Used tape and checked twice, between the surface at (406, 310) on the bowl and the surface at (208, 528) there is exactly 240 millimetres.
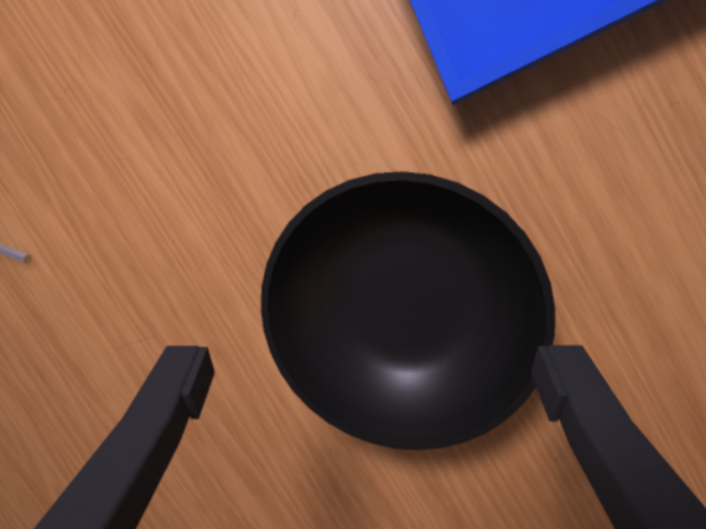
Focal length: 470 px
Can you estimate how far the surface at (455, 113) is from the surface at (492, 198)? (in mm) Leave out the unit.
49
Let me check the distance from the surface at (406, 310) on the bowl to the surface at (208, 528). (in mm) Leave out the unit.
240
